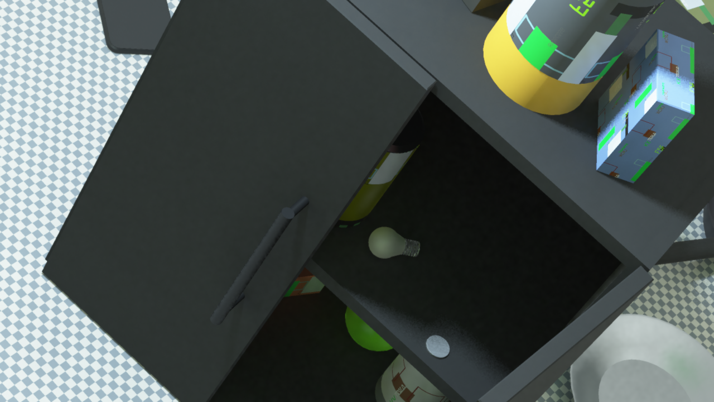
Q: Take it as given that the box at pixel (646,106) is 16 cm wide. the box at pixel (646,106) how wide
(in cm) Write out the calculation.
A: True size ≈ 16.0 cm (from the question)
So the width is 16.0 cm.
